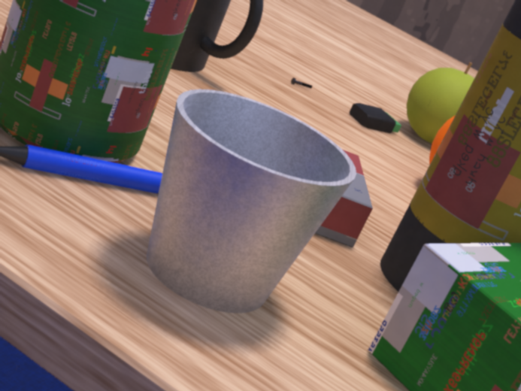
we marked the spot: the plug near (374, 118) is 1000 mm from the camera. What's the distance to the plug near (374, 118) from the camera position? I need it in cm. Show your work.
Distance = 100.0 cm (given)
There's nothing to calculate: the depth is 100.0 cm.
